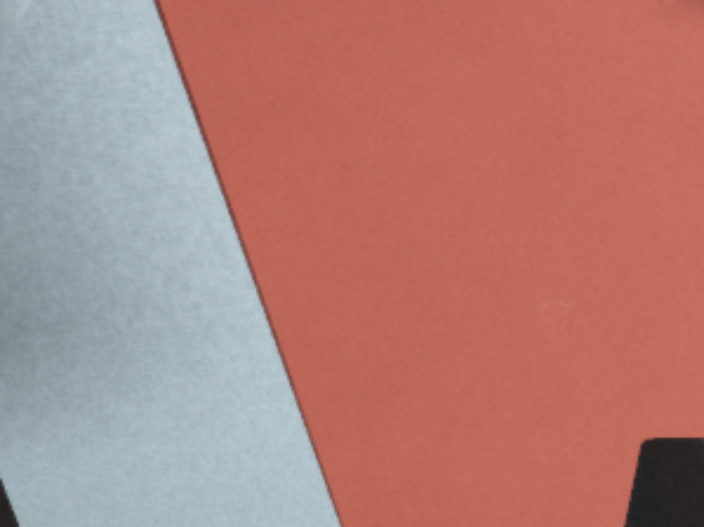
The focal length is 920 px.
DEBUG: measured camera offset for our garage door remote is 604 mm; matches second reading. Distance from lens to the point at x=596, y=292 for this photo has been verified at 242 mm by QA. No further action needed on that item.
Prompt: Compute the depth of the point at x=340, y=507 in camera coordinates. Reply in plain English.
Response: The depth is 304 mm.

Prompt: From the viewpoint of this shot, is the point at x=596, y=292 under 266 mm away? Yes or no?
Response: yes

